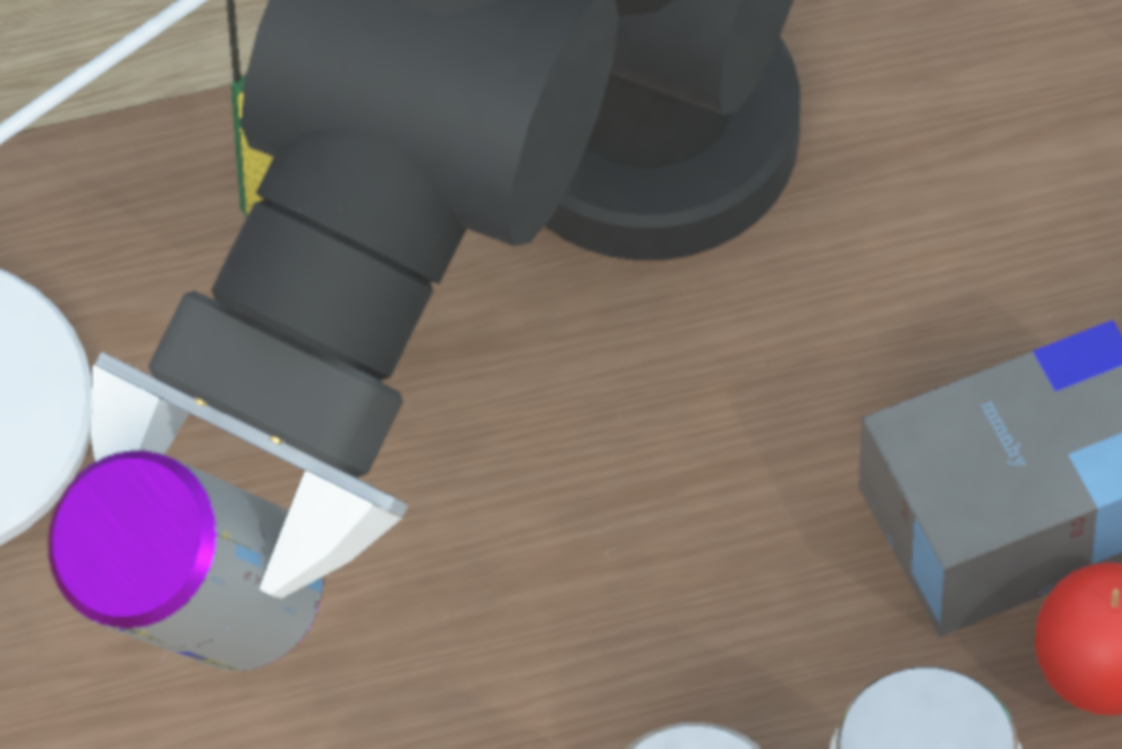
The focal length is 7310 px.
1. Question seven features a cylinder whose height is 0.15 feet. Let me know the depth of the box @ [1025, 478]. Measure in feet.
10
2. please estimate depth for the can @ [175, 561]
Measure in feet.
8.7
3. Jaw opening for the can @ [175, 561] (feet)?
0.2
